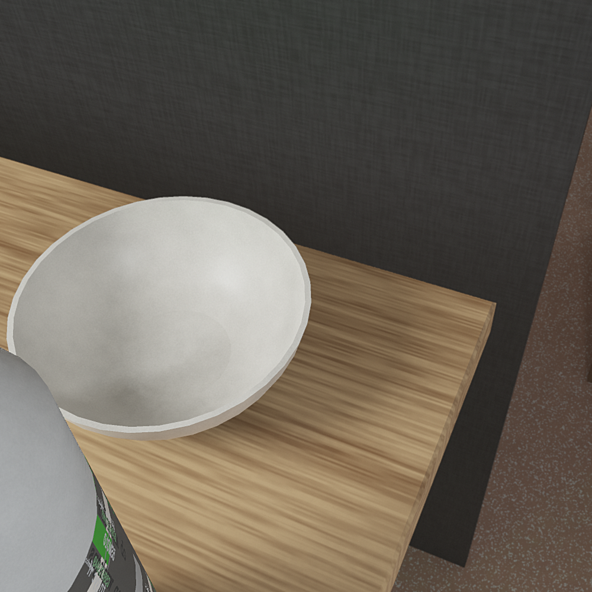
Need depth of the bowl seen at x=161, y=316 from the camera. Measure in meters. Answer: 0.451 m from the camera.
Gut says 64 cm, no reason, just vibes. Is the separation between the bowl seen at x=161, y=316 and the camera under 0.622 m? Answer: yep
